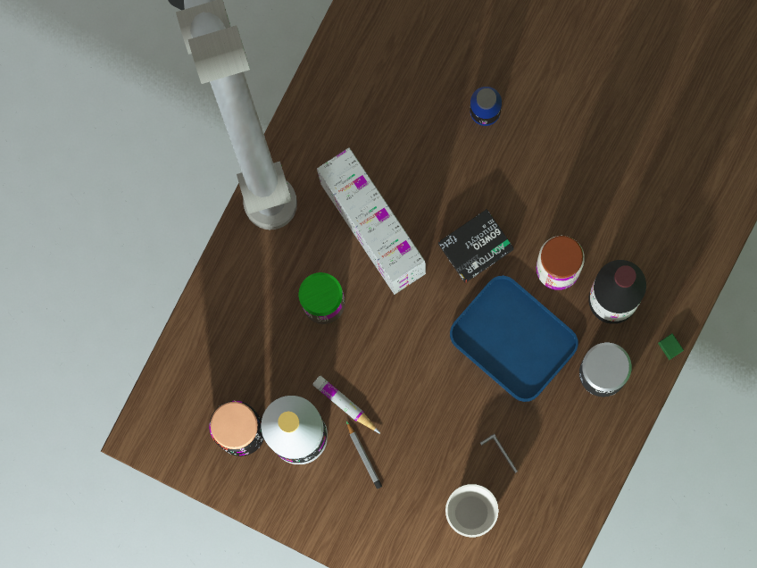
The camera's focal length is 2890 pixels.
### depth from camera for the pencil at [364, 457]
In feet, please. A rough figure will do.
~15ft

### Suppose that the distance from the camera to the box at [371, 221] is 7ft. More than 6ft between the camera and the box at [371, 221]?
Yep

